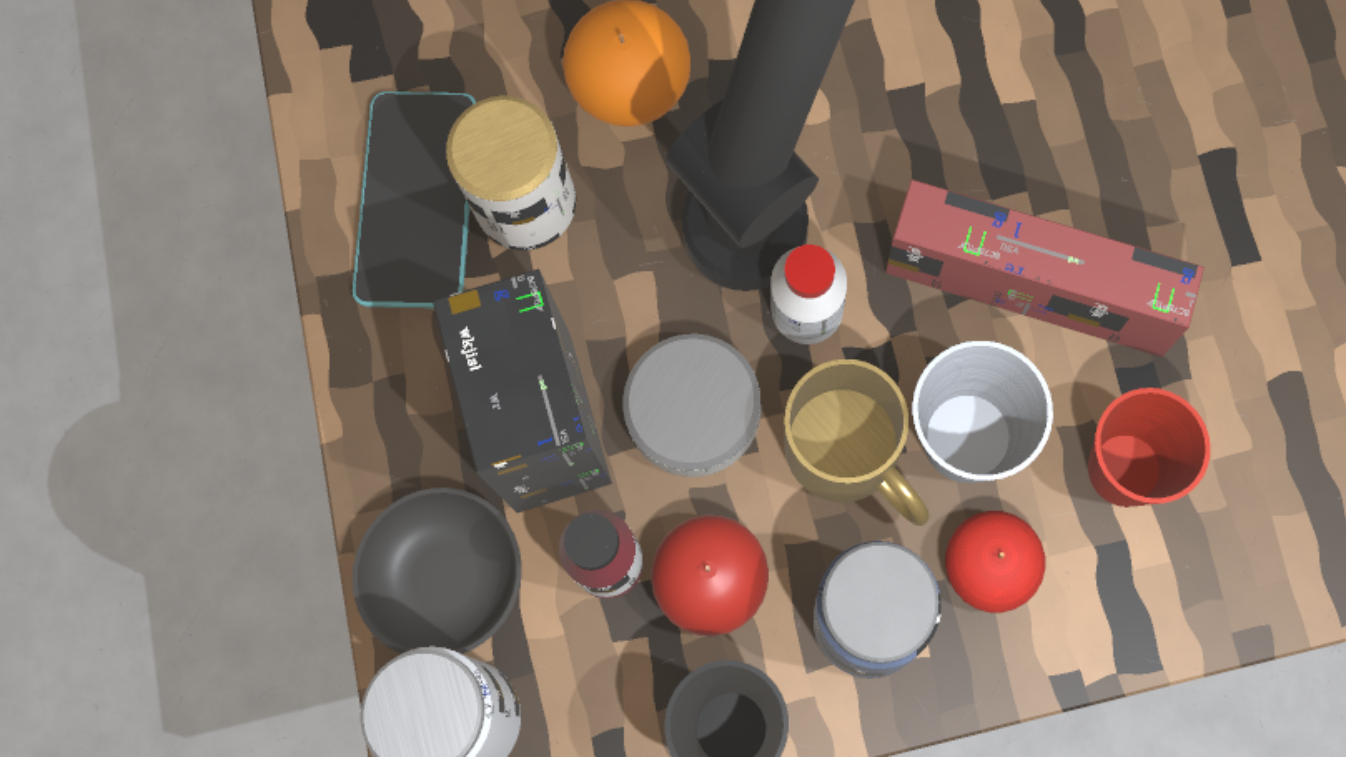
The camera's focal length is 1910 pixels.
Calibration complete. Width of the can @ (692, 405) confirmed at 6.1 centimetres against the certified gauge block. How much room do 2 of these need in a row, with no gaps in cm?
12.2
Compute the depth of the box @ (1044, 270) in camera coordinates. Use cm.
83.8
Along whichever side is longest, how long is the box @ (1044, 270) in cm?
13.4
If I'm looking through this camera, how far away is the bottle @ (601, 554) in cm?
77.3
